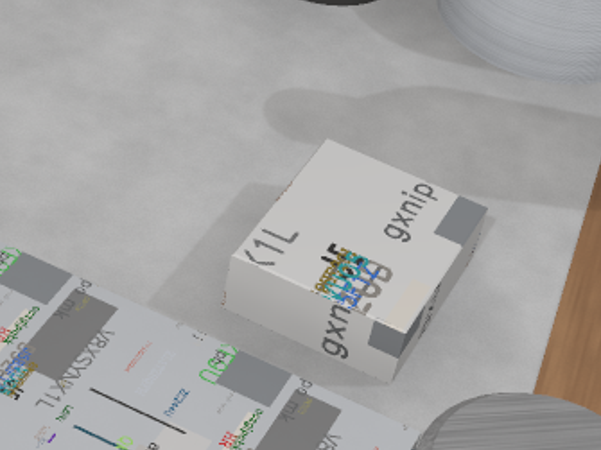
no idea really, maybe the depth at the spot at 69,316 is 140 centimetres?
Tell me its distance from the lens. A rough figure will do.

70 centimetres.

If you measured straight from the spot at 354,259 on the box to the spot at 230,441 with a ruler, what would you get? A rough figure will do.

10 centimetres.

